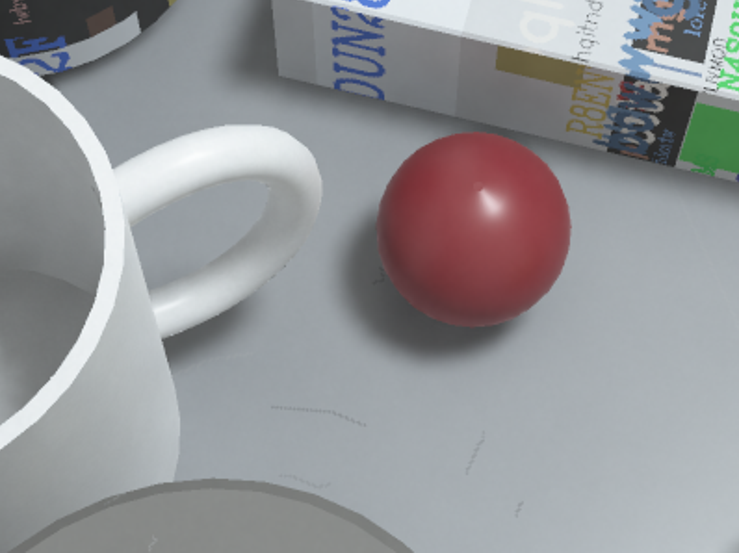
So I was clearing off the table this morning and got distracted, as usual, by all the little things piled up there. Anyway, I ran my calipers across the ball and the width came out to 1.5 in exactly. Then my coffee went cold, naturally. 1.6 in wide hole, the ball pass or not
Yes.
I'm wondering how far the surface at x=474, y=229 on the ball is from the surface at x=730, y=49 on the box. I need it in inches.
2.7 in
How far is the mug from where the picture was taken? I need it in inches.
It's 14.9 in away.
